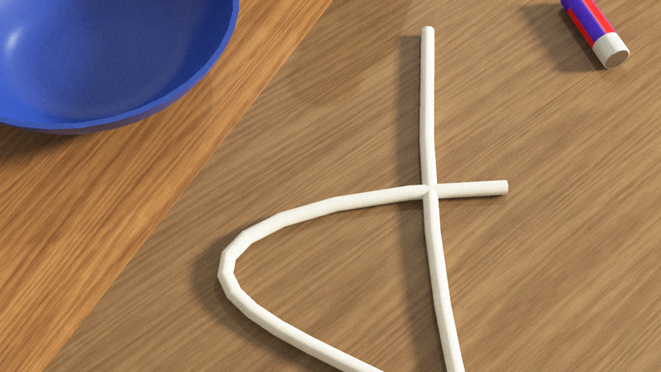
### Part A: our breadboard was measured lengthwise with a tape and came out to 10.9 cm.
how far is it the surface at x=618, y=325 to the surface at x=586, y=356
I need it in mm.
21 millimeters

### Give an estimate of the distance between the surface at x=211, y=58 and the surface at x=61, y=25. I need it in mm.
110 millimeters

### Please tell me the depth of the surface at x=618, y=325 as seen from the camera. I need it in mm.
345 millimeters

